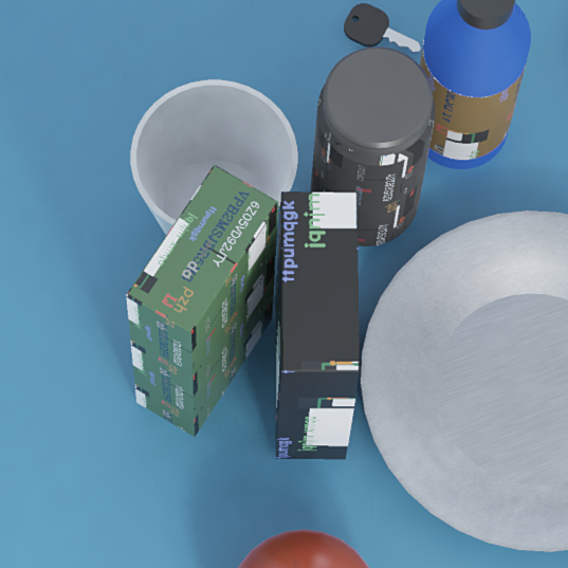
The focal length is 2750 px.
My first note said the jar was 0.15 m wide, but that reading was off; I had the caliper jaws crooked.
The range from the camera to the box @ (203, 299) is 1.35 m.
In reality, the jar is 0.06 m wide.
